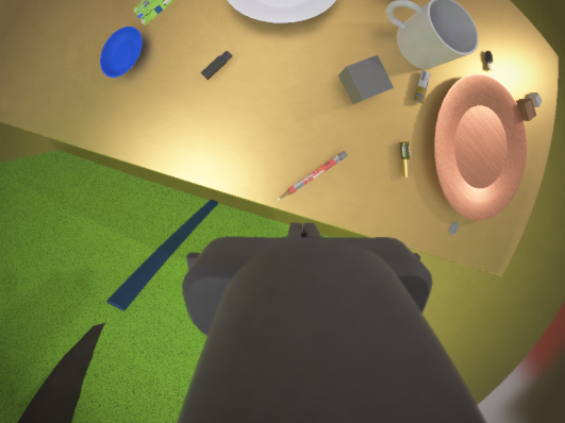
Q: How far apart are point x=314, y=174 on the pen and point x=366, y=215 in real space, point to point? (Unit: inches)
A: 4
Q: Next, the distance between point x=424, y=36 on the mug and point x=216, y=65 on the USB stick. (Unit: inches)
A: 11
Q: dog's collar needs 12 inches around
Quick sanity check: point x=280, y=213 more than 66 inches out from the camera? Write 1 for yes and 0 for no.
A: 0
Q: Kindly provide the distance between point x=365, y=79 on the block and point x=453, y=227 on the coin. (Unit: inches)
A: 12
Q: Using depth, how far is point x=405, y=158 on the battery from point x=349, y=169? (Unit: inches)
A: 3
